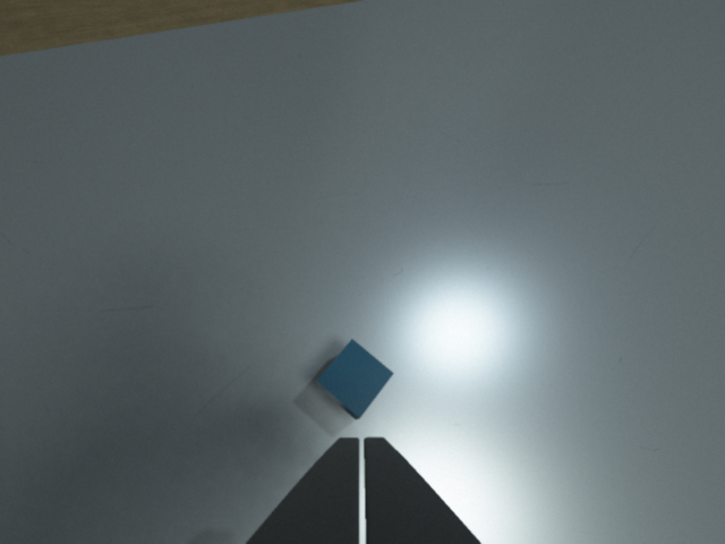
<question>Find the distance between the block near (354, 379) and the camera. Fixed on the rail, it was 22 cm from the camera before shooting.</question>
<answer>22 cm</answer>
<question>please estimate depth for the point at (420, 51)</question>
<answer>37.1 cm</answer>
